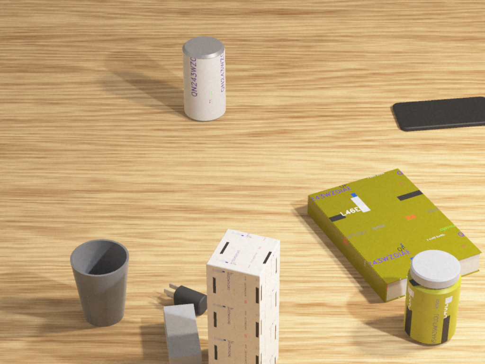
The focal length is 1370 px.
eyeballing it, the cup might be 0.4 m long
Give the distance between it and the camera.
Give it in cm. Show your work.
Actual span ≈ 11.1 cm
Edge pixels: (95, 240), (115, 323)
Span in the image = √((115 - 95)² + (323 - 240)²) = 85 px
Depth = focal length × actual span / span in the image = 1370 × 11.1 / 85 = 178.9 cm
